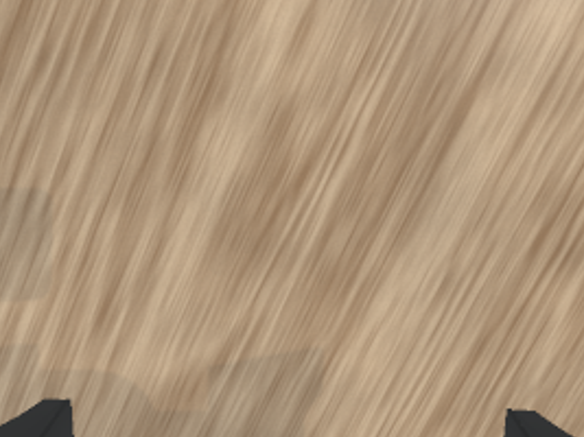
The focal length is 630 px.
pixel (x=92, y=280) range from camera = 19.8 cm
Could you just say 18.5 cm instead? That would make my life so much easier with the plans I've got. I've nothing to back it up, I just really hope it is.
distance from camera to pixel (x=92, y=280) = 19.8 cm
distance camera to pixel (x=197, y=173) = 19.3 cm
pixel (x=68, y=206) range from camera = 19.3 cm
